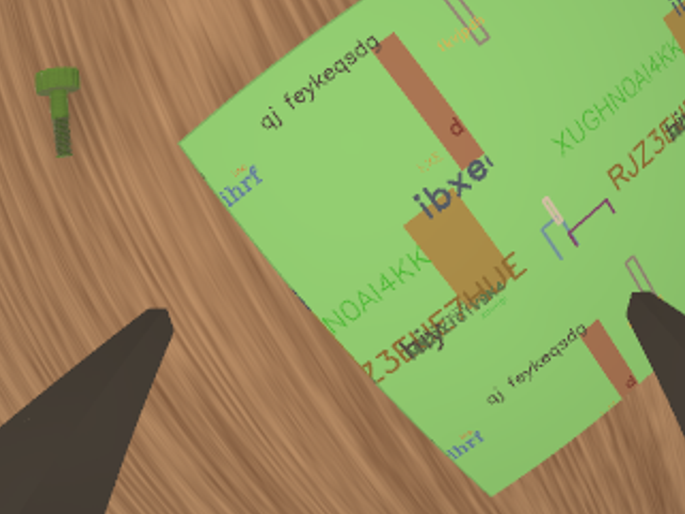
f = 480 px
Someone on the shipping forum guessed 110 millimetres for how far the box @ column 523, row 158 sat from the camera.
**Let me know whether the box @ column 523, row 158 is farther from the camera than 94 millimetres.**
yes

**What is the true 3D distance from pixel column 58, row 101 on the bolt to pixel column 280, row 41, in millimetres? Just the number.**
92

